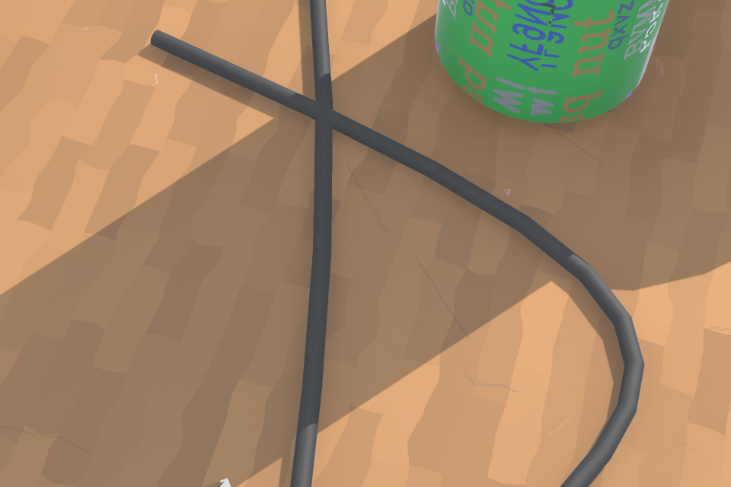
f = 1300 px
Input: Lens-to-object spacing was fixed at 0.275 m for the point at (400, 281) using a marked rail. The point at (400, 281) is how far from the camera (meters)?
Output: 0.275 m
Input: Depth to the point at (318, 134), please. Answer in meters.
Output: around 0.292 m
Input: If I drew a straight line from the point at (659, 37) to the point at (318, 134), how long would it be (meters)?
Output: around 0.09 m
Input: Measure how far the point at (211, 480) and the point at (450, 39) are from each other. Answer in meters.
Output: around 0.113 m
